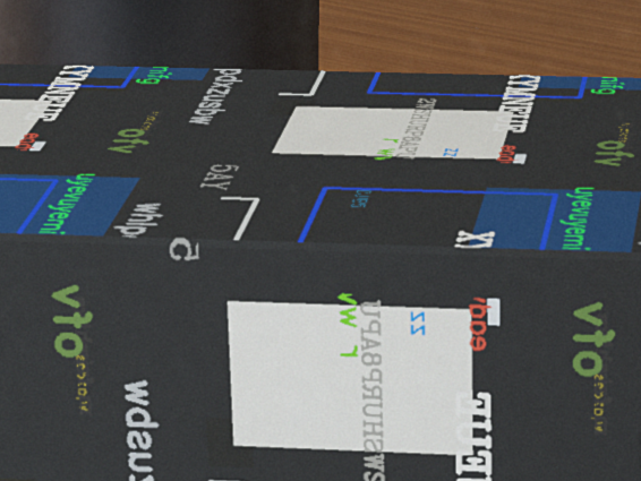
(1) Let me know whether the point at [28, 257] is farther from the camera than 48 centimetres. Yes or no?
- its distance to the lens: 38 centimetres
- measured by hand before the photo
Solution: No
